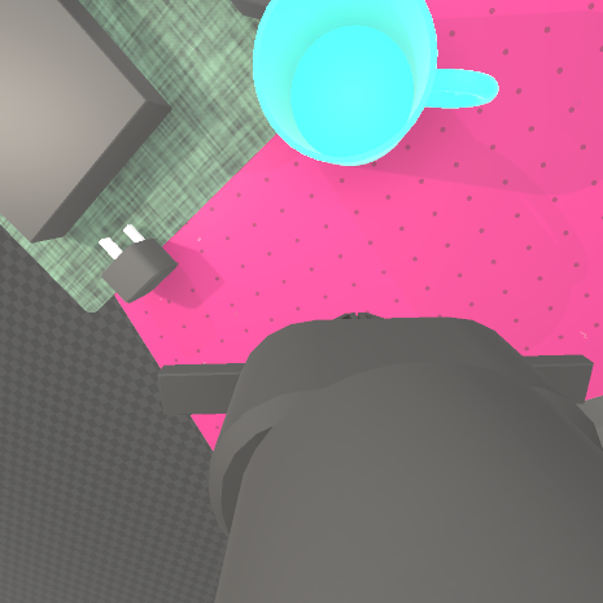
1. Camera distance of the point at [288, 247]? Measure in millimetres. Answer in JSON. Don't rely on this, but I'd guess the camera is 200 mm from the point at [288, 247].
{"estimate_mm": 281}
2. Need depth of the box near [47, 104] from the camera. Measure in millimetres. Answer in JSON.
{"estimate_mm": 246}
